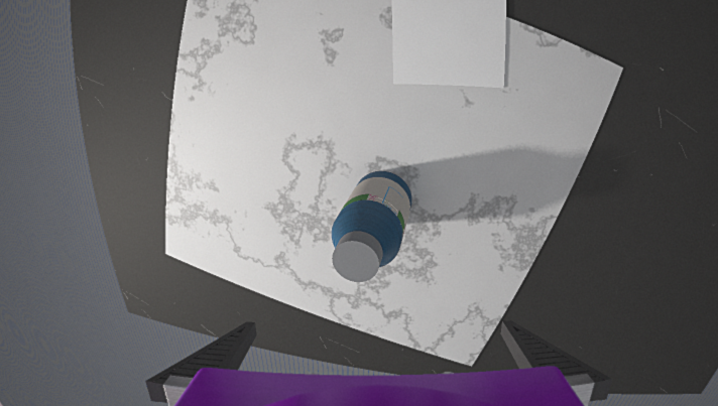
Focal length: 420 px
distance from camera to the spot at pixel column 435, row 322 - 39 centimetres
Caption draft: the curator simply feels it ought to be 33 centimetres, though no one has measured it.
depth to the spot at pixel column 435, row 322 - 39 centimetres
